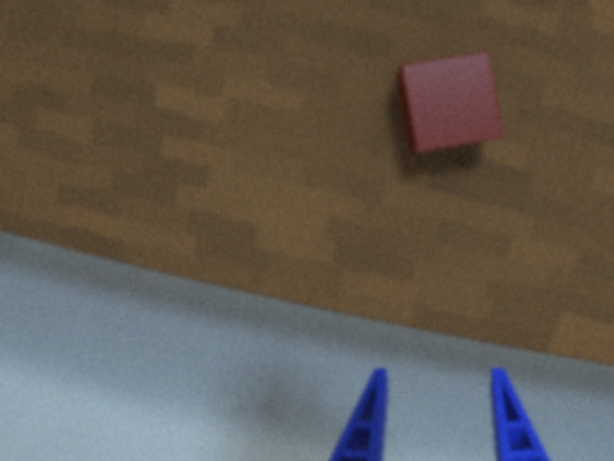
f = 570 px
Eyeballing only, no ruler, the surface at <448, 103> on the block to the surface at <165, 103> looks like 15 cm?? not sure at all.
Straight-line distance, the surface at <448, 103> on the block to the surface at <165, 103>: 16.9 cm.
